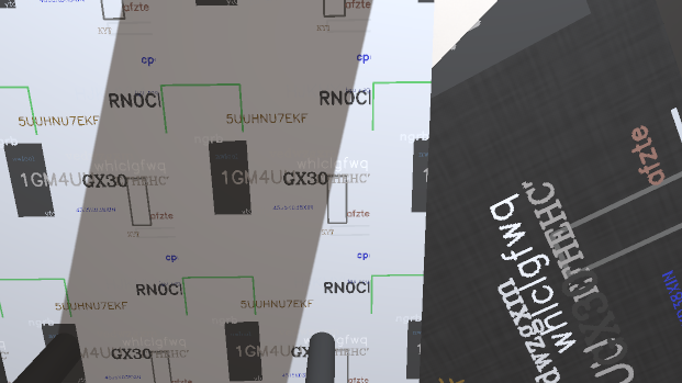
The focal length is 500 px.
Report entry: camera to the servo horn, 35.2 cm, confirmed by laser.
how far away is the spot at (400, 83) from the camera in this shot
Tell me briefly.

Somewhere near 21.4 cm.

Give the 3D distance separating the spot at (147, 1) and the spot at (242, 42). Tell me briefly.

4.1 cm

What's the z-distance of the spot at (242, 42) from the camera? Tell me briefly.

Roughly 20.8 cm.

